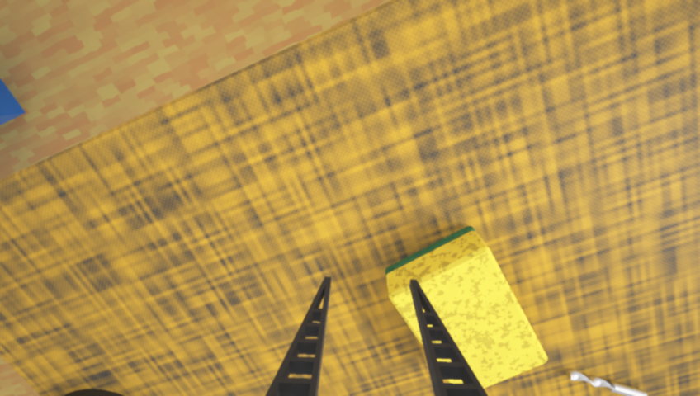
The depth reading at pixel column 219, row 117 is 7.5 inches.
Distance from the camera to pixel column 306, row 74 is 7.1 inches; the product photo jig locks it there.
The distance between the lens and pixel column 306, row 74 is 7.1 inches.
